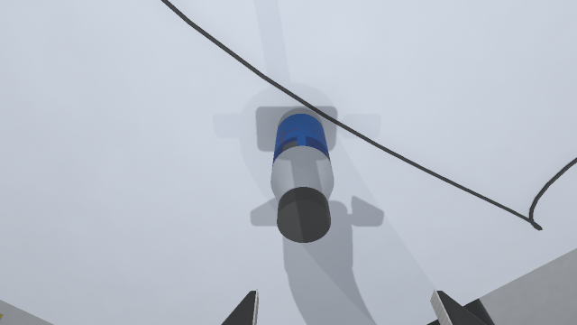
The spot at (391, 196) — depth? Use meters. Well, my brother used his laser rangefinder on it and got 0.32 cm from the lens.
That 0.32 cm doesn't fit this picture. I'd estimate 0.319 m.
